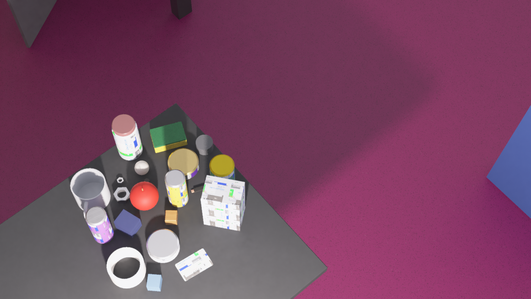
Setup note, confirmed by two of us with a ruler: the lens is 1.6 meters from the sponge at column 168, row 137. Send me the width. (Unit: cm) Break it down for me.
Distance = 160.0 cm (from the question)
Edges: (152, 141), (184, 132)
Size in pixels = sqrt((184 - 152)^2 + (141 - 132)^2) = 33 px
Focal length ≈ 790 px
Real size = distance * size in pixels / focal length = 160.0 * 33 / 790 = 6.7 cm
